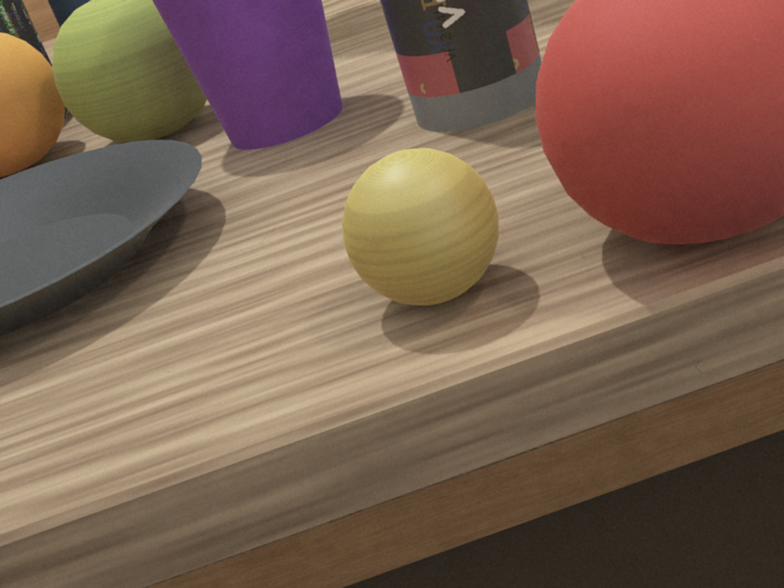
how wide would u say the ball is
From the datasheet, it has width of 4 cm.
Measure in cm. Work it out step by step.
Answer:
Real span ~ 4.0 cm (from the question)
Answer: 4.0 cm
